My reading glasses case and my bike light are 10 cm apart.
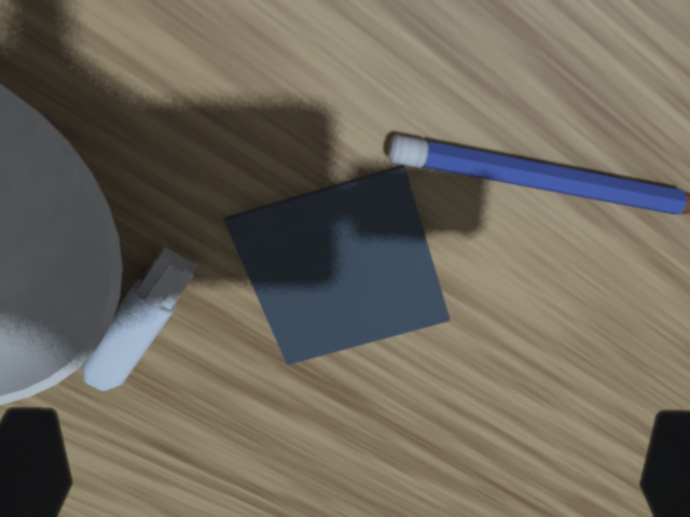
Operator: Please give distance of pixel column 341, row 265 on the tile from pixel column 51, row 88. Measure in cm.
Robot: The distance is about 10 cm.
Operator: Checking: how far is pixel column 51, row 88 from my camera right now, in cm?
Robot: 21 cm or so.
